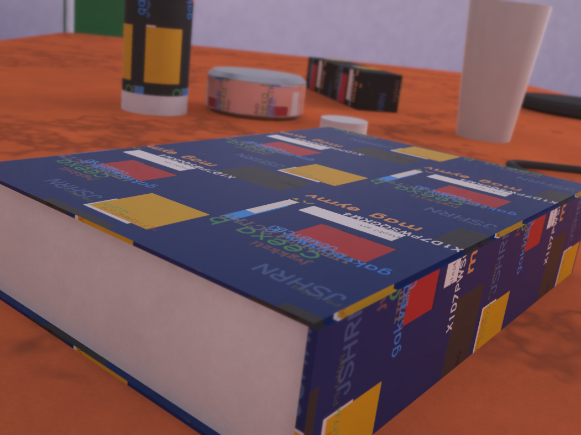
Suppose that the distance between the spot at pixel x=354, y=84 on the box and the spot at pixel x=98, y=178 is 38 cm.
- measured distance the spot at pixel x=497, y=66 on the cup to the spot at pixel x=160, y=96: 20 cm
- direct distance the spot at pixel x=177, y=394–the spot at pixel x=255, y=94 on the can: 30 cm
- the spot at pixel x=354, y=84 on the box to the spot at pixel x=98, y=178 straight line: 38 cm
